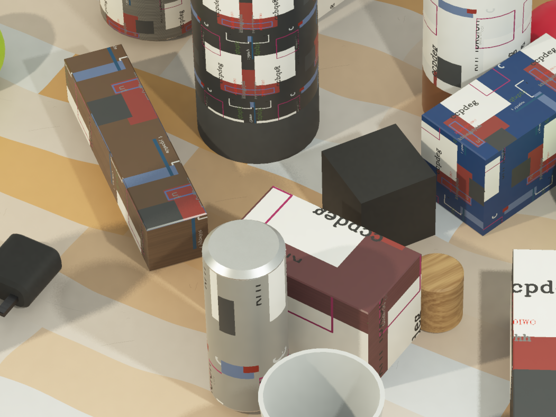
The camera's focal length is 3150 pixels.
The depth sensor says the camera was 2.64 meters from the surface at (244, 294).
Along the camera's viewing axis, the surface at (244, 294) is 2.64 meters out.
